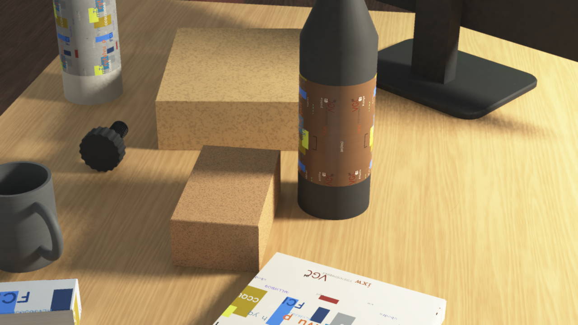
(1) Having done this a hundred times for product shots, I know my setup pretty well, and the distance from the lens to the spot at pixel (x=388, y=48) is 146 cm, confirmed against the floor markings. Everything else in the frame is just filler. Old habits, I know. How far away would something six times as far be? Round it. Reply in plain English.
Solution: That comes to 876 cm.
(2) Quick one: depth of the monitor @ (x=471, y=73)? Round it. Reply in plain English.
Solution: Depth: 137 cm.
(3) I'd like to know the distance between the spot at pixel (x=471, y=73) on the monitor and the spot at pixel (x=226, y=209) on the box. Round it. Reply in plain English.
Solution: It comes to 57 cm.
